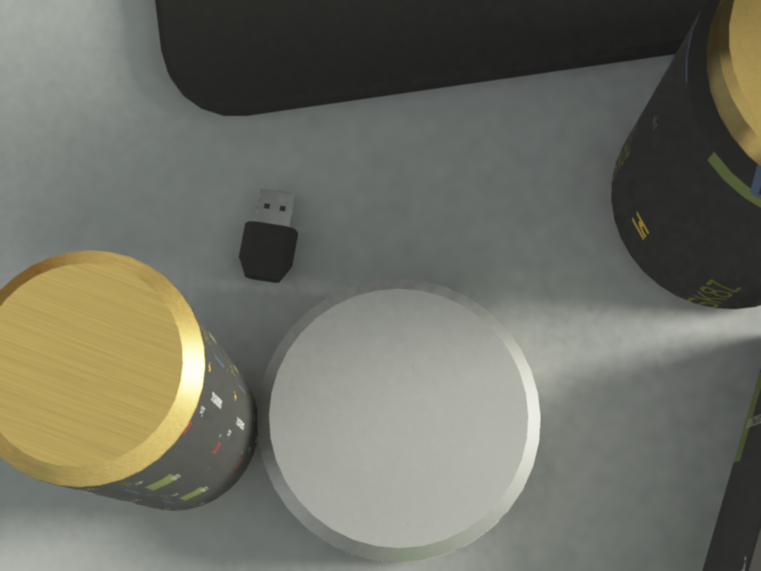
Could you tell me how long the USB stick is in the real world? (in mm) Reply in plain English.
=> Looks like 31 millimeters.
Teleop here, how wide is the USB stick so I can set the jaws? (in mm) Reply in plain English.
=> About 18 millimeters across.
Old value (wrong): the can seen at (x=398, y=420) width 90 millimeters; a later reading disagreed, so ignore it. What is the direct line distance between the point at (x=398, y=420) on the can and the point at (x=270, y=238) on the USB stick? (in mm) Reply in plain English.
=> It's about 79 millimeters.
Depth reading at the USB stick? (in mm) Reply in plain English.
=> Close to 406 millimeters.
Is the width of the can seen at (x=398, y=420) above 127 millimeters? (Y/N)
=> N
